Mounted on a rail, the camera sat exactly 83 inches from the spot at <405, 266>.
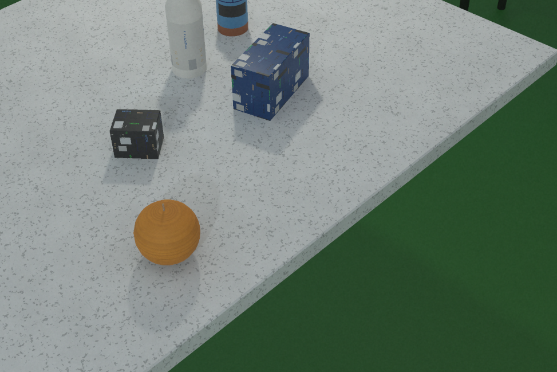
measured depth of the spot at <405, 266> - 83 inches
